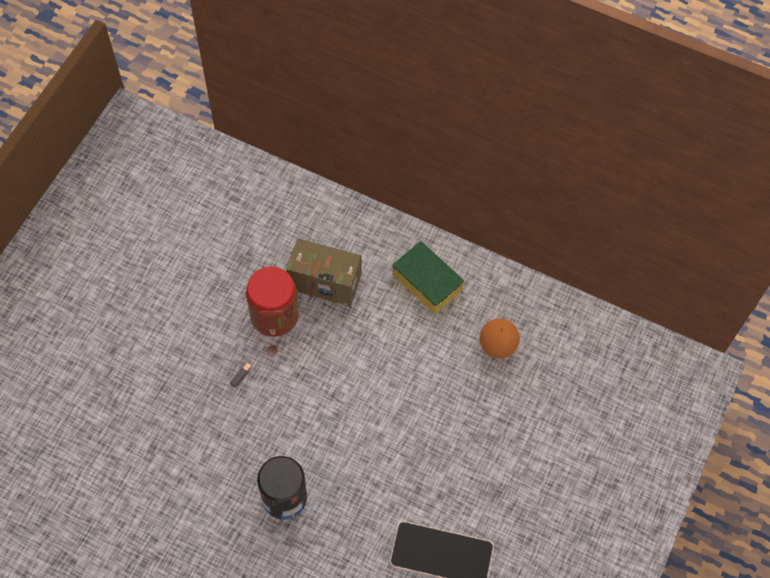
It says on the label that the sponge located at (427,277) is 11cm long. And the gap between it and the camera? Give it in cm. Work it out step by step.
Actual size: about 11.0 cm (from the question)
Endpoints: (404, 254), (451, 299)
Size in pixels = sqrt((451 - 404)^2 + (299 - 254)^2) = 65 px
Focal length: about 1260 px
Distance = focal length * actual size / size in pixels = 1260 * 11.0 / 65 = 213.2 cm
